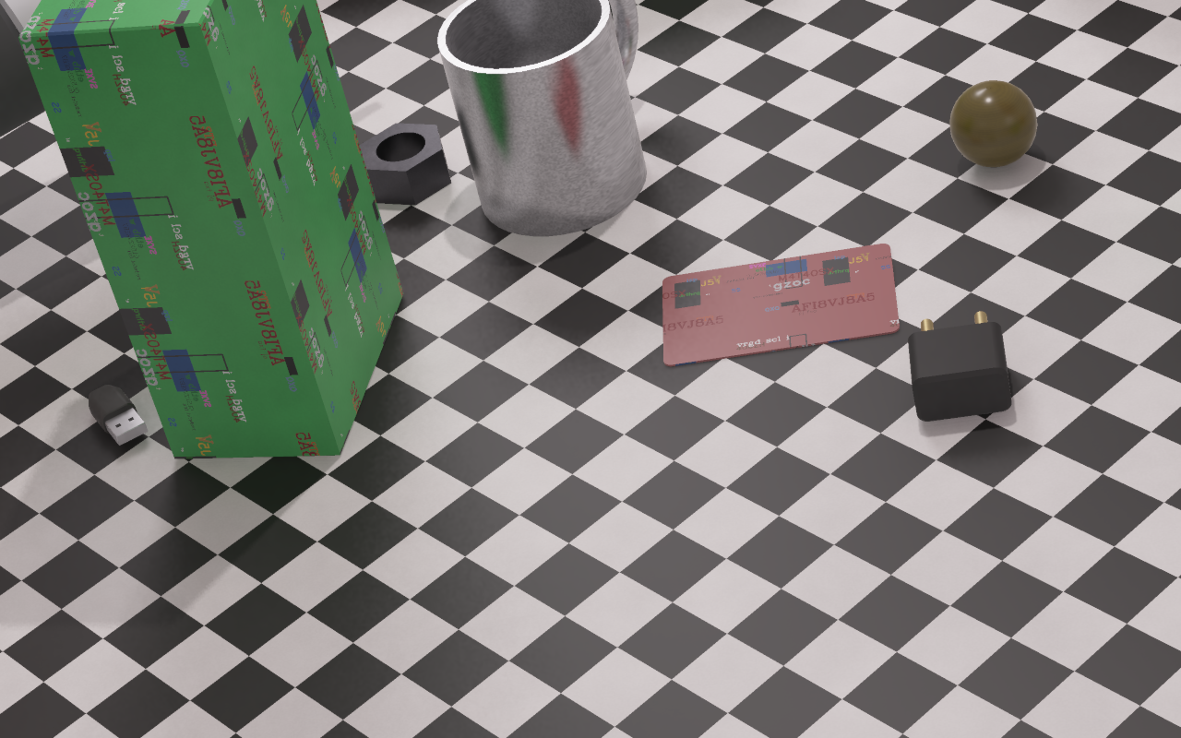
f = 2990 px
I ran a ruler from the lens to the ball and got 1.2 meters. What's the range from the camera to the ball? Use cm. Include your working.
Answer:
Depth ≈ 120.0 cm (your figure)
So the depth is 120.0 cm.
